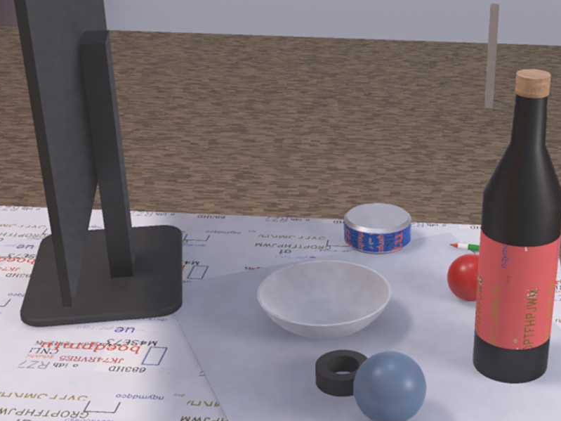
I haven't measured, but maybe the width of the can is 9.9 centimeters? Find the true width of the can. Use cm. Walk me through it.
Distance from the camera ≈ 118.9 cm
Edge pixels: (344, 228), (411, 228)
Span in pixels = 411 - 344 = 67 px
Focal length ≈ 960 px
Actual span = distance from the camera * span in pixels / focal length = 118.9 * 67 / 960 = 8.3 cm
